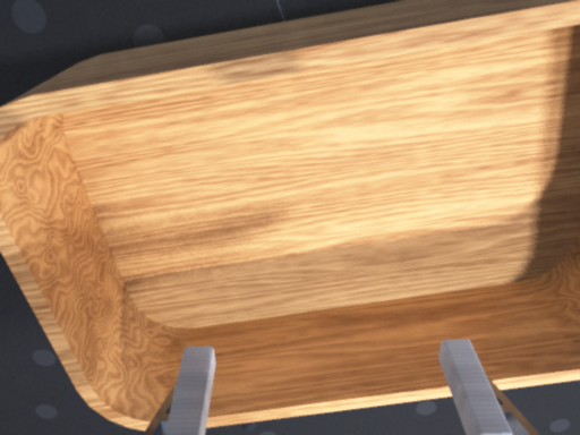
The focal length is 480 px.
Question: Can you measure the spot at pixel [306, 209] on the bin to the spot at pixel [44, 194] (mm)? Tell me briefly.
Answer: Somewhere around 117 mm.

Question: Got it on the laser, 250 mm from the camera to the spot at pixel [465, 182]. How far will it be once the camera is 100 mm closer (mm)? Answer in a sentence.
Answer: Going by the figure you gave, it's 150 mm.

